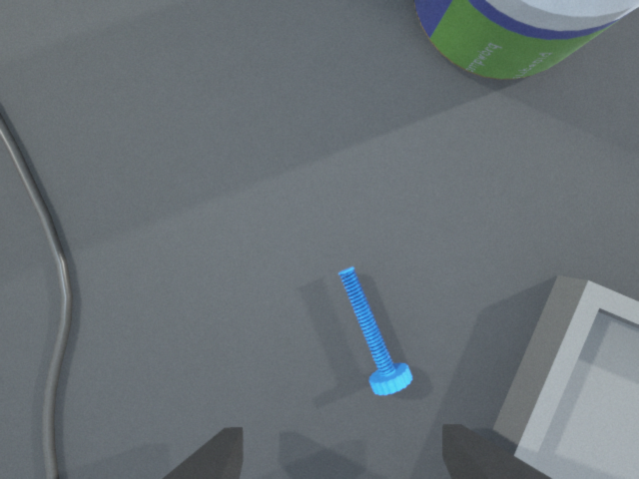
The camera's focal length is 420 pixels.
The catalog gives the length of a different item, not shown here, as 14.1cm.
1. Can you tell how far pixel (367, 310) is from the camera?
14.3cm
